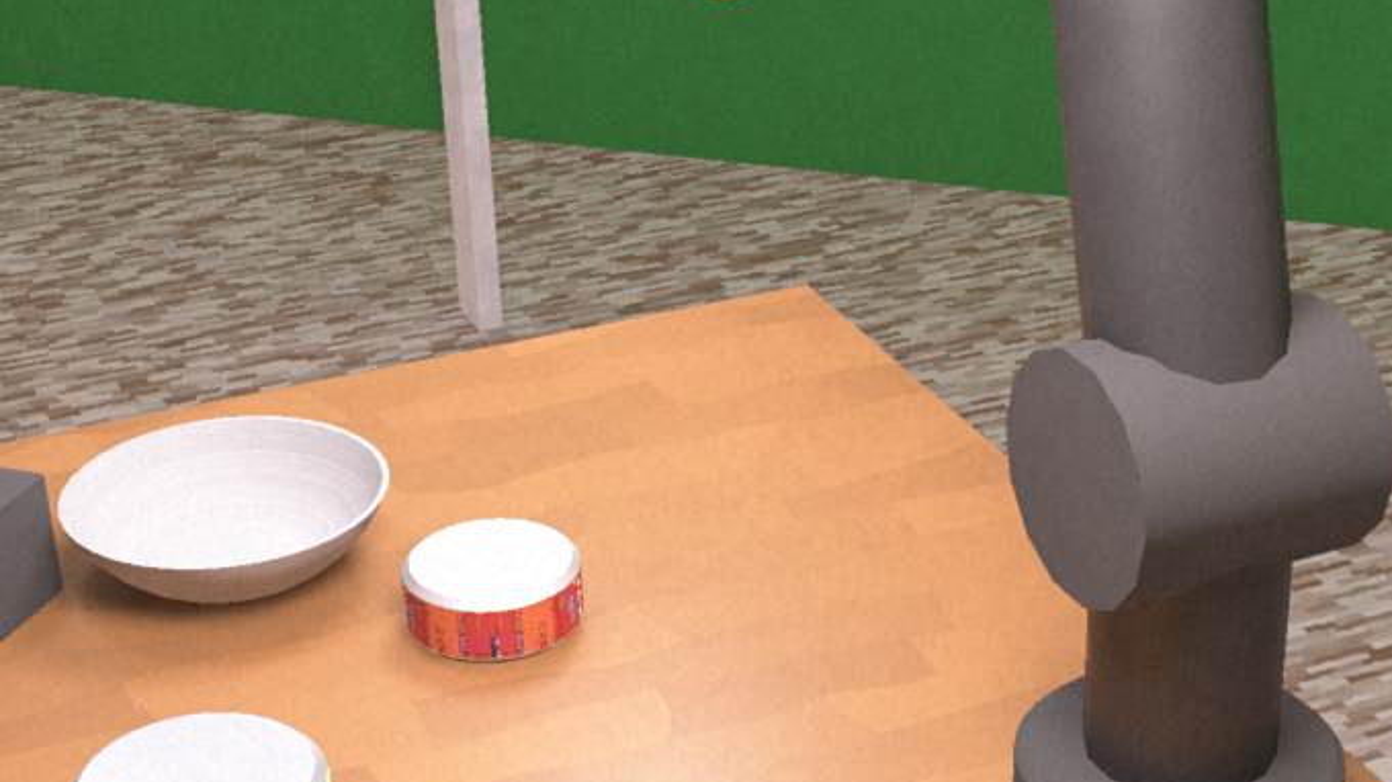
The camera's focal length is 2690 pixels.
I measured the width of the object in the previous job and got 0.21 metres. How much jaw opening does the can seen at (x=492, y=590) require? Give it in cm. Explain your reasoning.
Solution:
Depth ~ 126.4 cm
Opposite edges: (404, 591), (582, 591)
Size in pixels = 582 - 404 = 178 px
Actual size = depth * size in pixels / focal length = 126.4 * 178 / 2690 = 8.4 cm
